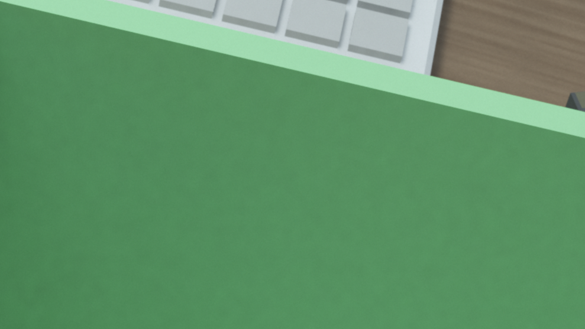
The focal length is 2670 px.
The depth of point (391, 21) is 0.792 m.
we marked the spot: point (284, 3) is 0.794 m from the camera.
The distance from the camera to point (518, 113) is 0.489 m.
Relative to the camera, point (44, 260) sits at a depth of 0.537 m.
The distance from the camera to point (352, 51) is 0.785 m.
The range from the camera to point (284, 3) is 0.794 m.
